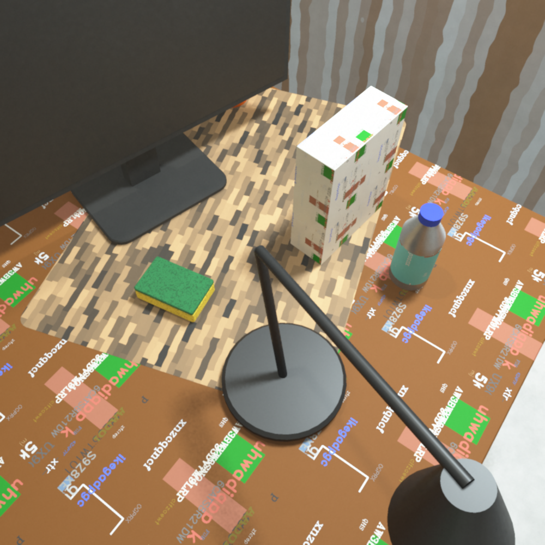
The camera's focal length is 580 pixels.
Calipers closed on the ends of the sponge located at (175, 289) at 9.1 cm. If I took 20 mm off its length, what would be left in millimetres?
71 mm
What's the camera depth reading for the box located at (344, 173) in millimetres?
about 666 mm
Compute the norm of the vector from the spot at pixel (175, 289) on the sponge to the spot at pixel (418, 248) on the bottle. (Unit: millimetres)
about 308 mm
